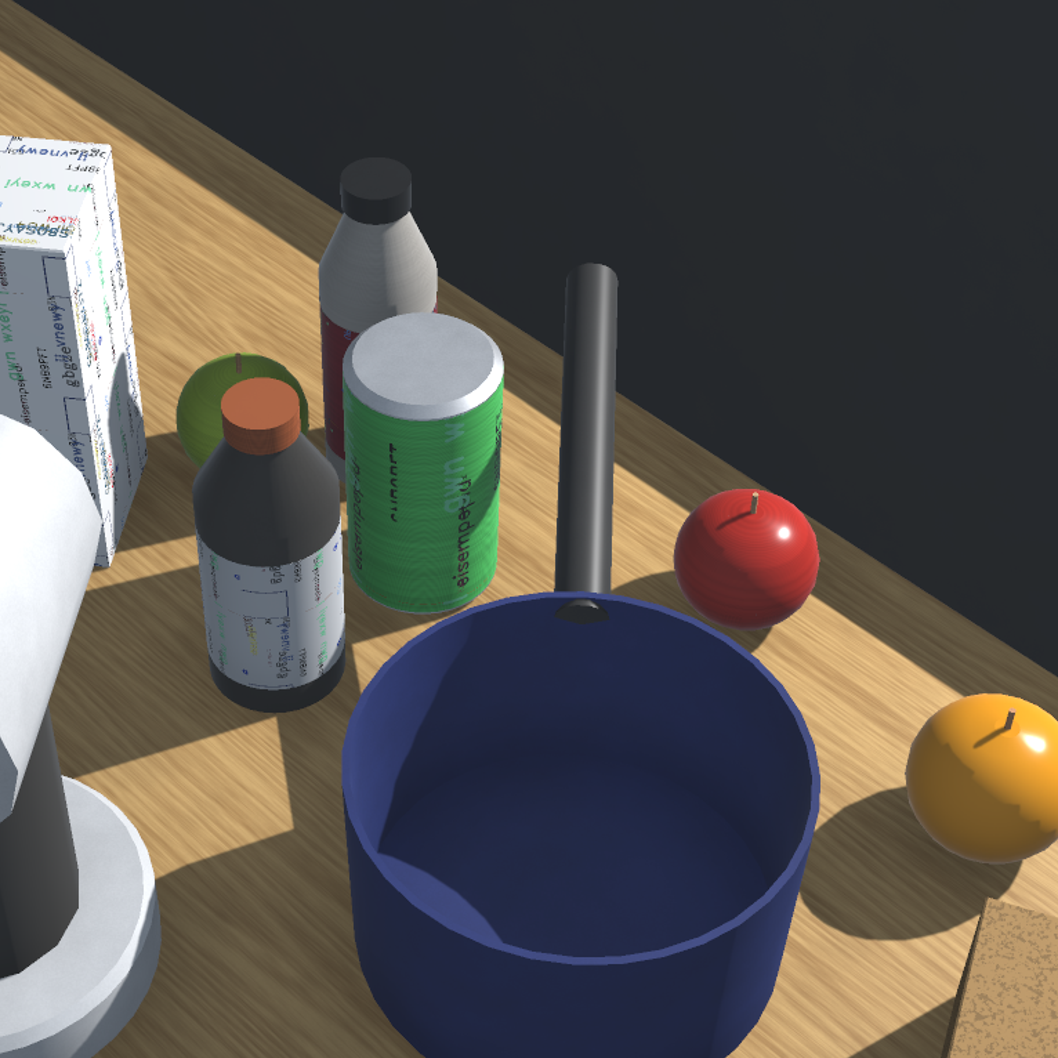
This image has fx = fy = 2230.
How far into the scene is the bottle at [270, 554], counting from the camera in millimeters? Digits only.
870

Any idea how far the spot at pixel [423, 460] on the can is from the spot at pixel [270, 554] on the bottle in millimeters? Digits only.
80

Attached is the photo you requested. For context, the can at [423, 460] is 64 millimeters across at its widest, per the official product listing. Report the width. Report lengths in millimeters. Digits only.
64

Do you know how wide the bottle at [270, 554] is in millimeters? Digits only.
57

